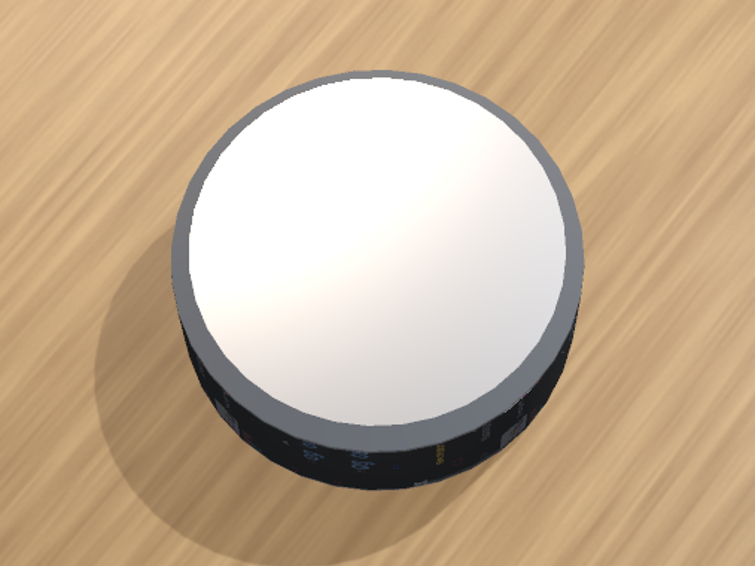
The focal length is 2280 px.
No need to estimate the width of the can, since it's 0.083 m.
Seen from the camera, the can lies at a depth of 0.461 m.
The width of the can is 0.083 m.
